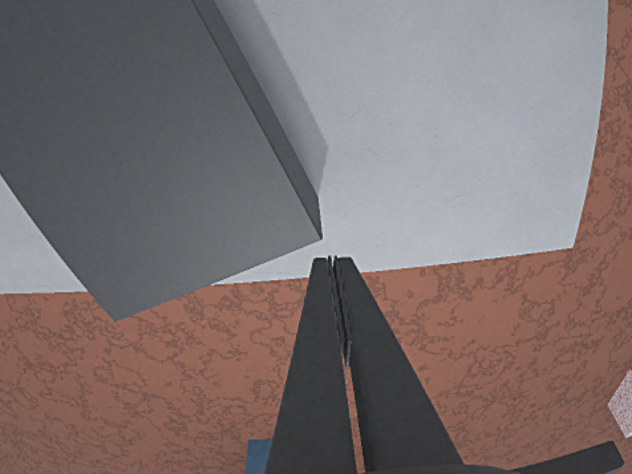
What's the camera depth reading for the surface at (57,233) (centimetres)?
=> about 18.6 centimeters
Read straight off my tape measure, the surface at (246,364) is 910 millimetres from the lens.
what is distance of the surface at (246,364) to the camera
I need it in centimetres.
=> 91 centimeters
